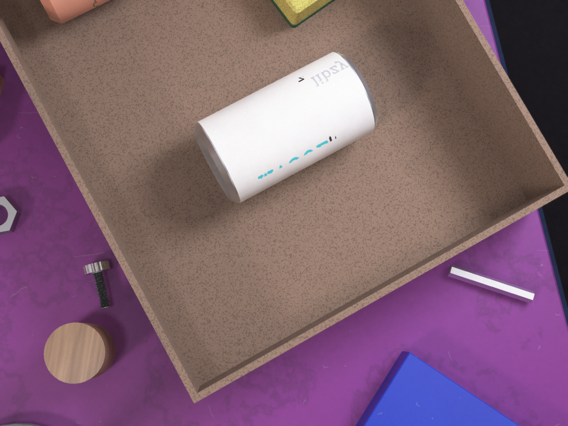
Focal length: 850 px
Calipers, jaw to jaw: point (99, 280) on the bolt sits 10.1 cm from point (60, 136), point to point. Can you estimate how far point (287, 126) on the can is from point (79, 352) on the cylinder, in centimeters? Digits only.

19

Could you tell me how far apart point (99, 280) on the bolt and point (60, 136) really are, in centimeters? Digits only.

10.1

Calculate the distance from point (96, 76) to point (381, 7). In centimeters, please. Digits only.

20.9

